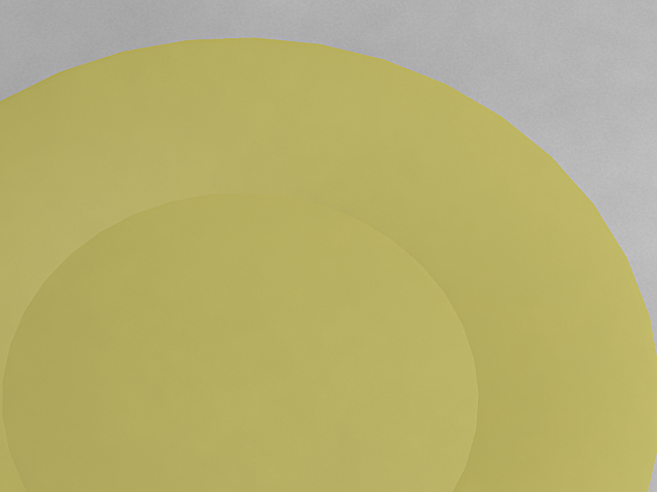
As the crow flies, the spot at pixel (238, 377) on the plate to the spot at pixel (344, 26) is 14 cm.
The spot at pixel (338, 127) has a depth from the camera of 68.9 cm.
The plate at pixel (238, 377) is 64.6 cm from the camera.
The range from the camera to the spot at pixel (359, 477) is 62.9 cm.
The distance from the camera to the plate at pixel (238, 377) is 64.6 cm.
